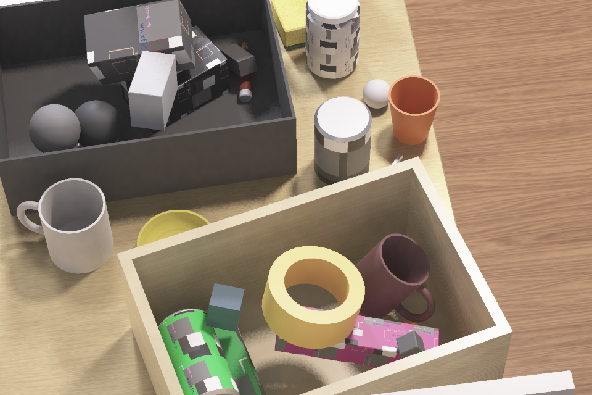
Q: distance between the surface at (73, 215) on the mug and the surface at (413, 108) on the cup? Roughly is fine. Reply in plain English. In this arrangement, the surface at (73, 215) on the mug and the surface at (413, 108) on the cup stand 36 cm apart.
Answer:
36 cm, as you mentioned.
